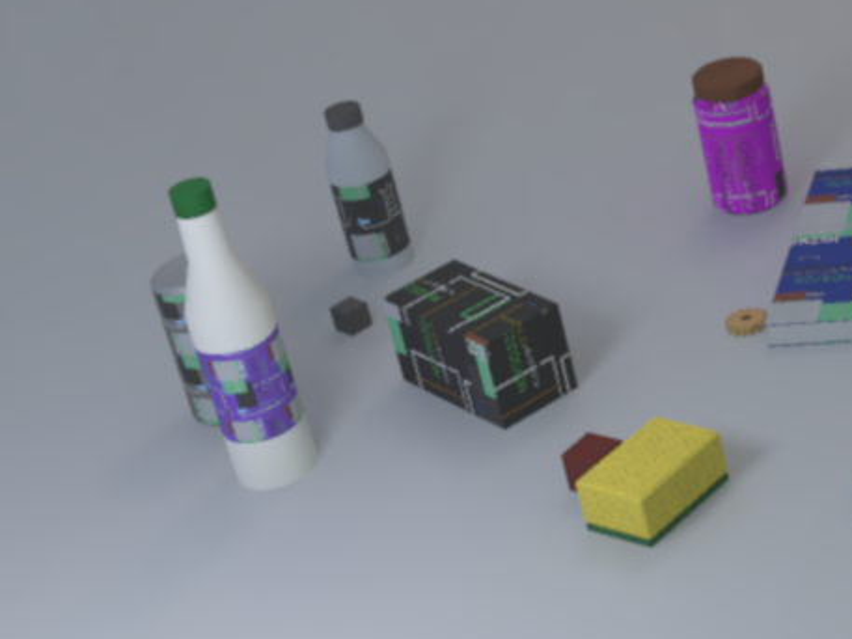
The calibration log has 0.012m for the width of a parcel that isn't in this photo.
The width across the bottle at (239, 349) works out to 0.06m.
